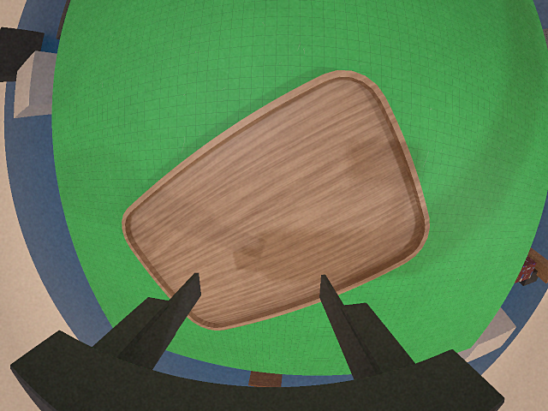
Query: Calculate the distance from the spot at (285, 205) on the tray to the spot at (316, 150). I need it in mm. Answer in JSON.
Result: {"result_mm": 50}
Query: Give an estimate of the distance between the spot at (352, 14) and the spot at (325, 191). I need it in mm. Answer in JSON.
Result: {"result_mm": 153}
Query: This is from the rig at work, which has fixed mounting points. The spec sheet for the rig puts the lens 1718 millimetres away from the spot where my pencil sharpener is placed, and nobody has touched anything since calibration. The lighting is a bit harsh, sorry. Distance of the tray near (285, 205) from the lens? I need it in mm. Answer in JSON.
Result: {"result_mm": 172}
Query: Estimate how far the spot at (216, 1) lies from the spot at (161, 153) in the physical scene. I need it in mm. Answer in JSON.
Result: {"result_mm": 148}
